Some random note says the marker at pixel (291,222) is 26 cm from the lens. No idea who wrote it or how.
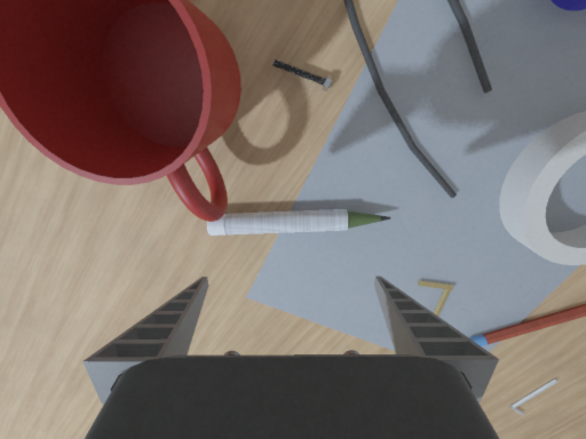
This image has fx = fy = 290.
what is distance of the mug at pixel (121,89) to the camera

17.6 cm.

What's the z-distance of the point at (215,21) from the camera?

16.6 cm.

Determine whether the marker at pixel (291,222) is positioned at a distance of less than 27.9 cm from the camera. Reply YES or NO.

YES.

